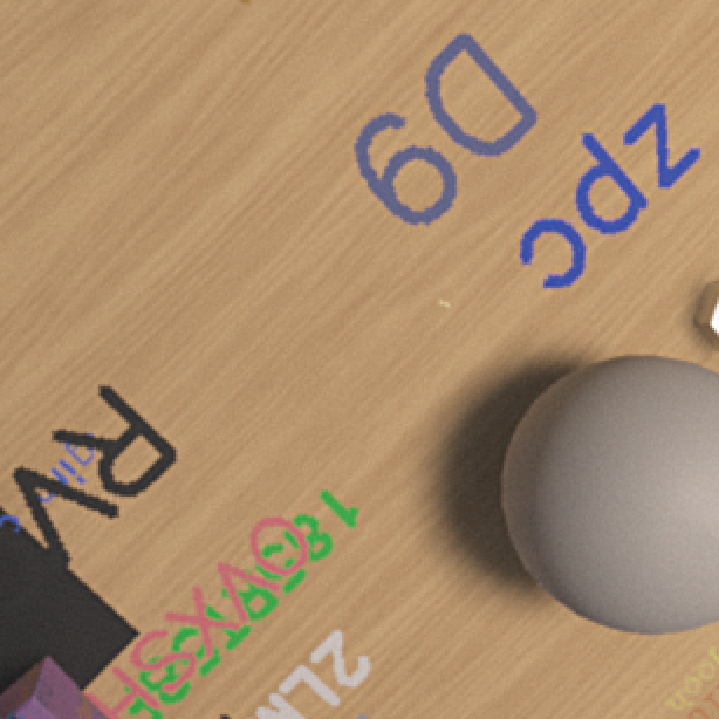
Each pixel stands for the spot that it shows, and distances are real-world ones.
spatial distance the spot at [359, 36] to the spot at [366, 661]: 16.5 cm.
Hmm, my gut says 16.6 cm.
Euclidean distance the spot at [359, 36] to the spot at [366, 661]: 16.5 cm.
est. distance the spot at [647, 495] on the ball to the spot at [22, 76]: 17.4 cm.
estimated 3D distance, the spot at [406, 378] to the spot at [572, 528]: 6.5 cm.
